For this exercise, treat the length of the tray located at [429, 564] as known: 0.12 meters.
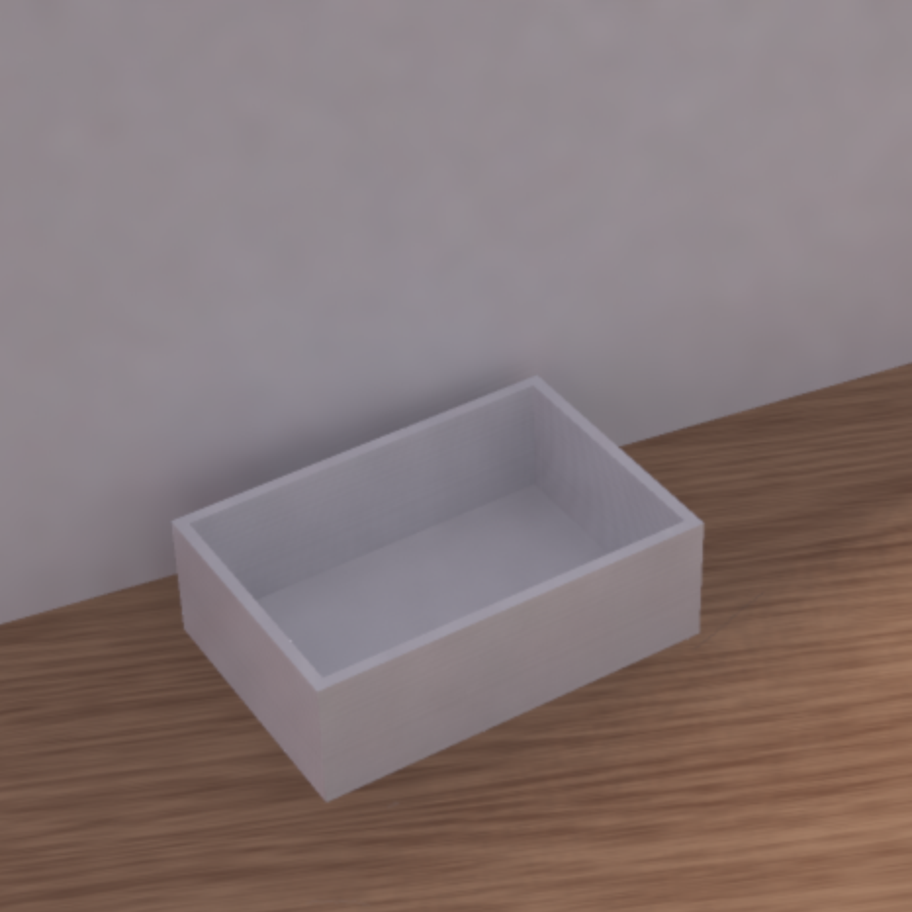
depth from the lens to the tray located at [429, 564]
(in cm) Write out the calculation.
Physical size = 12.0 cm (given)
Edge pixels: (222, 673), (653, 477)
Size in the image = √((653 - 222)² + (673 - 477)²) = 473 px
Focal length ≈ 2610 px
Depth = focal length · physical size / size in the image = 2610 · 12.0 / 473 = 66.2 cm
